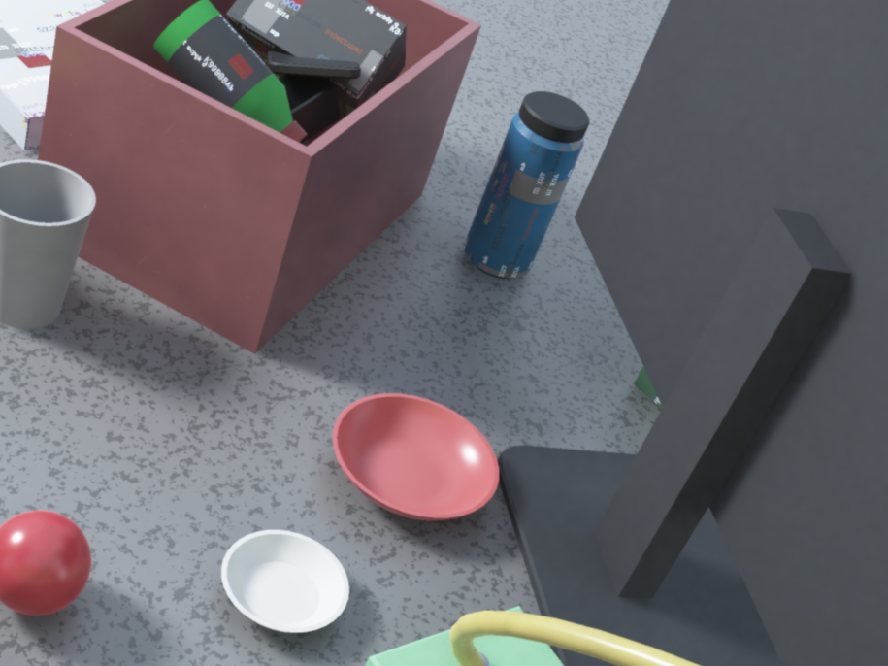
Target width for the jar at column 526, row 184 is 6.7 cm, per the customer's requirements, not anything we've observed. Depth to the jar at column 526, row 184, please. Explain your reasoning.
Actual size ≈ 5.9 cm
Edge pixels: (492, 170), (559, 200)
Apparent size = √((559 − 492)² + (200 − 170)²) = 73 px
Focal length ≈ 1340 px
Depth = focal length × actual size / apparent size = 1340 × 5.9 / 73 = 108.3 cm
